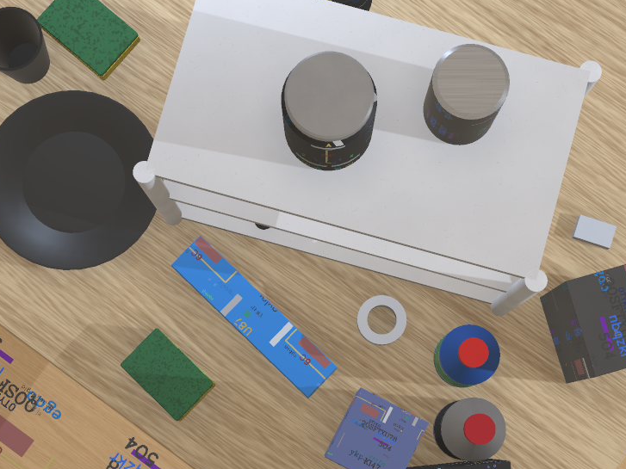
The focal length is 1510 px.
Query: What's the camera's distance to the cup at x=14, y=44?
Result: 1.7 m
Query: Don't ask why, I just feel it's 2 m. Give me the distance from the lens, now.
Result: 1.7 m
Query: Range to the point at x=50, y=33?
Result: 1.7 m
